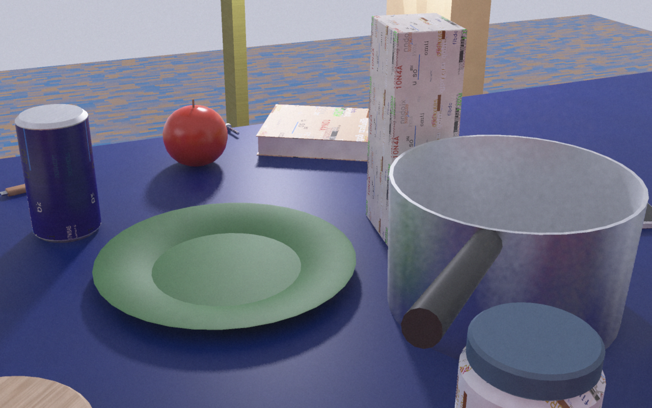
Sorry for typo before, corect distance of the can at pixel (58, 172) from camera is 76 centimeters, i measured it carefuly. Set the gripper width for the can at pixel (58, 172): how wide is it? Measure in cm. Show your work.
Depth = 76.0 cm (from the question)
Edges: (24, 177), (94, 168)
Size in the image = √((94 − 24)² + (177 − 168)²) = 71 px
Focal length ≈ 800 px
Physical size = depth × size in the image / focal length = 76.0 × 71 / 800 = 6.7 cm
